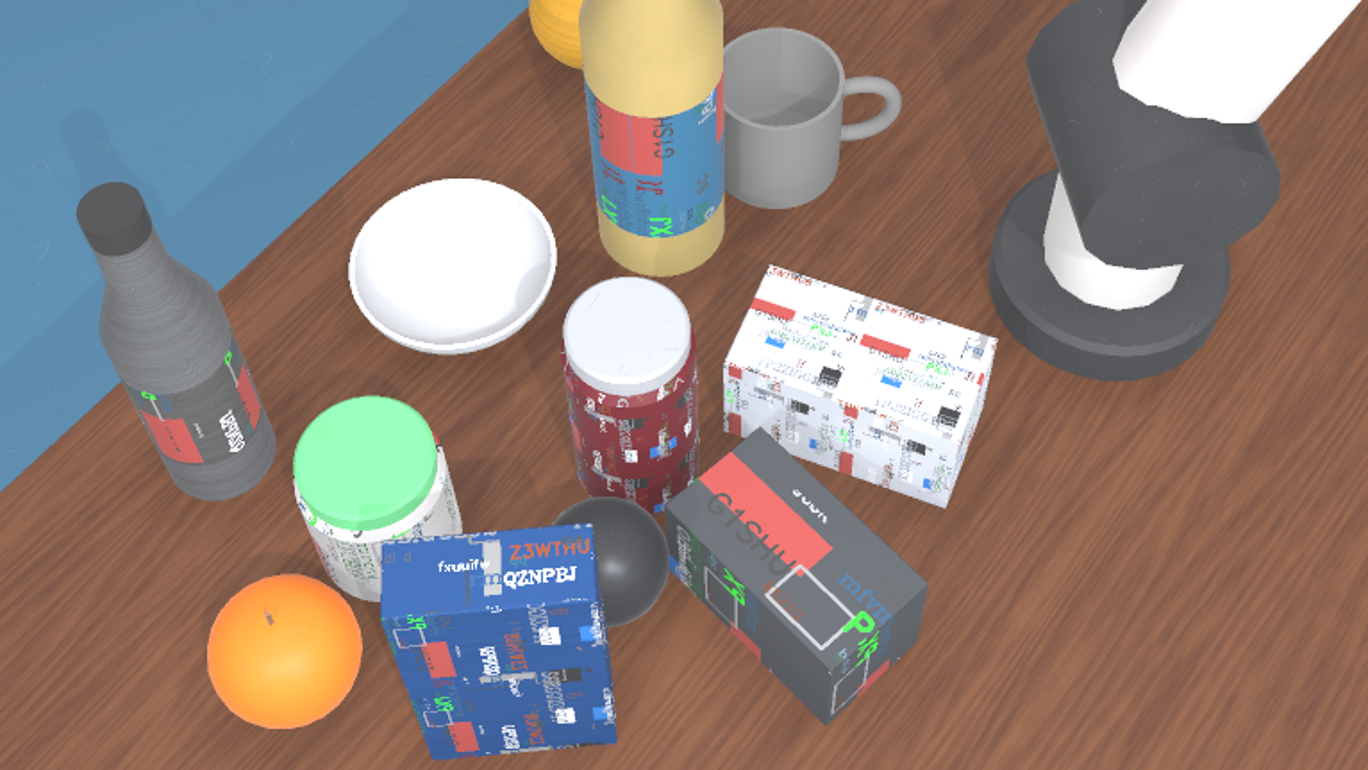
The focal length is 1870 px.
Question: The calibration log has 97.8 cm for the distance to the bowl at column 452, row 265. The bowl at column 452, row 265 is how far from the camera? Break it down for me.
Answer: Depth = 97.8 cm (from the question)
So the depth is 97.8 cm.
